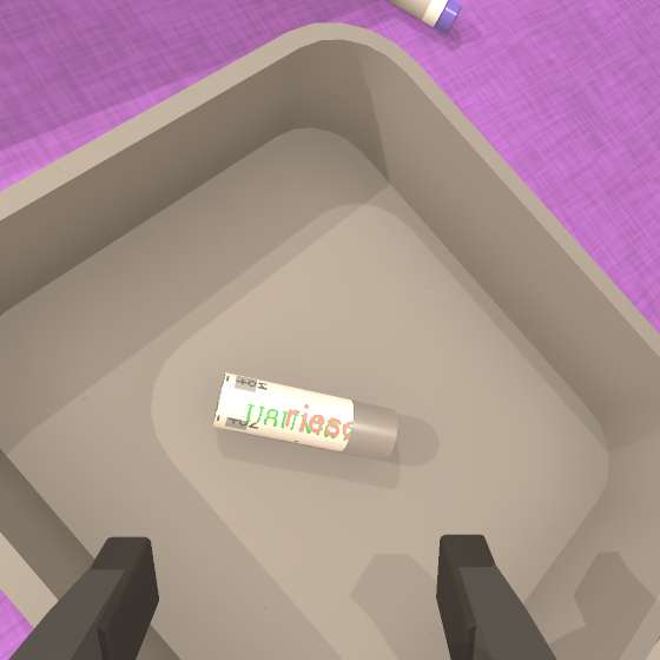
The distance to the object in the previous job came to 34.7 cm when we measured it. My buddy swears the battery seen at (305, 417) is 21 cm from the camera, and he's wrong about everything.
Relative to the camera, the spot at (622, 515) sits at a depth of 21.9 cm.
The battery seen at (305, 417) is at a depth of 19.3 cm.
